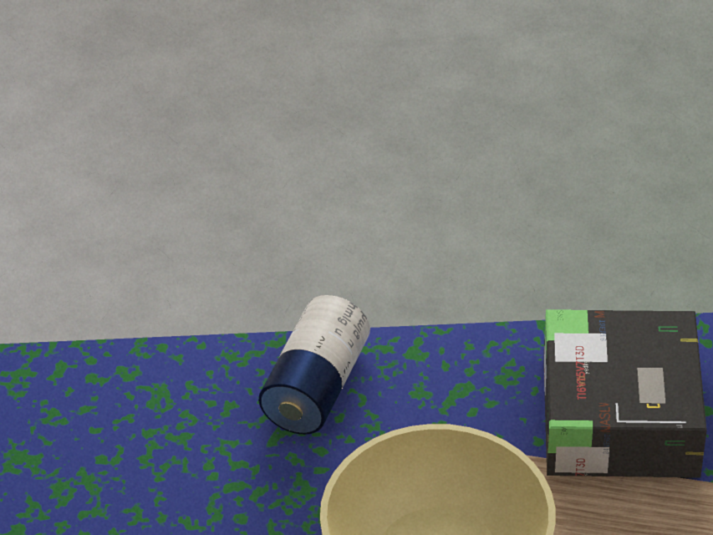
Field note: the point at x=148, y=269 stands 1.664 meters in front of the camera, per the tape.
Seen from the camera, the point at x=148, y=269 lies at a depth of 1.664 meters.
